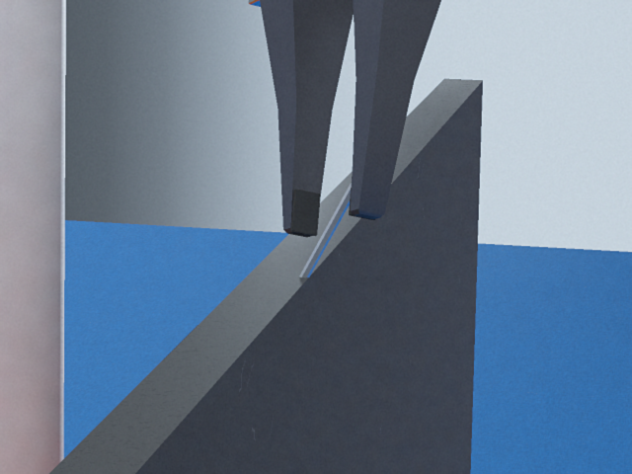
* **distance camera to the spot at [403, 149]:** 41 inches
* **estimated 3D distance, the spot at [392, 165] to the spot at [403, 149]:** 11 inches
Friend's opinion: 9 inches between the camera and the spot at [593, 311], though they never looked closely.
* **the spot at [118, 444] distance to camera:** 24 inches
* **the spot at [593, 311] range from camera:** 196 inches
